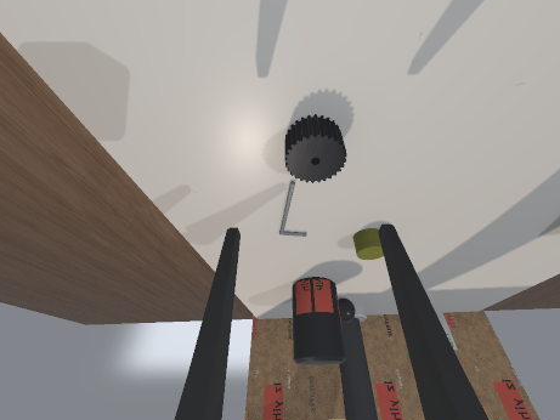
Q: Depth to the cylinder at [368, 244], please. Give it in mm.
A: 237 millimeters
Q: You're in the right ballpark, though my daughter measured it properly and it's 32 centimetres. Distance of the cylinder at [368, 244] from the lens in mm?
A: 320 millimeters
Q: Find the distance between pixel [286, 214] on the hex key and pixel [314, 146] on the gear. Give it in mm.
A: 132 millimeters
